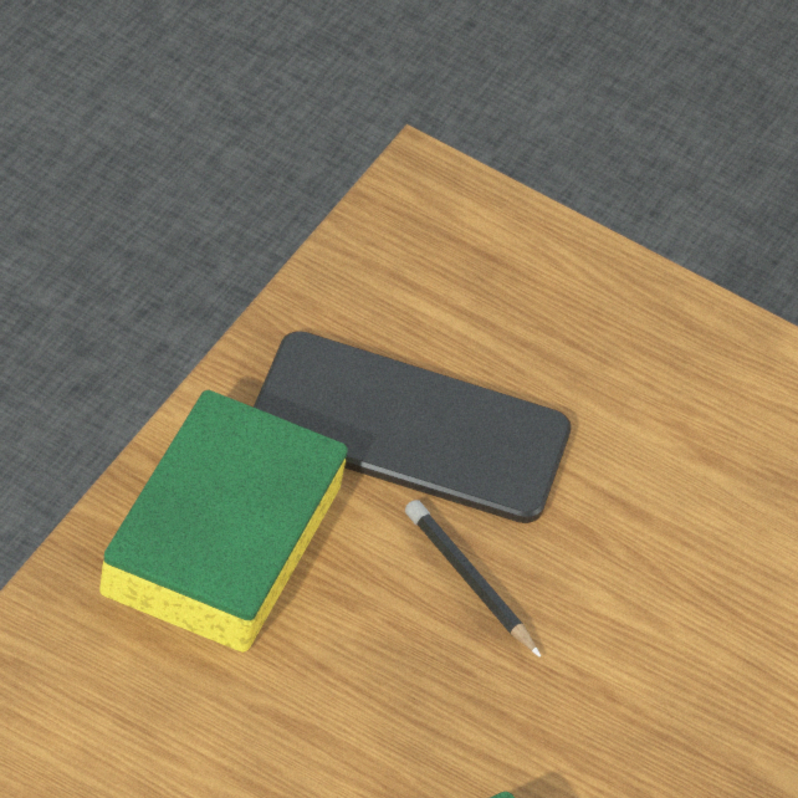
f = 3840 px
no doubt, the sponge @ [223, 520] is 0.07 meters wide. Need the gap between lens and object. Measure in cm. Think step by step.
Real size = 7.0 cm (from the question)
Edge pixels: (150, 478), (297, 561)
Apparent size = √((297 - 150)² + (561 - 478)²) = 169 px
Distance = focal length · real size / apparent size = 3840 · 7.0 / 169 = 159.1 cm
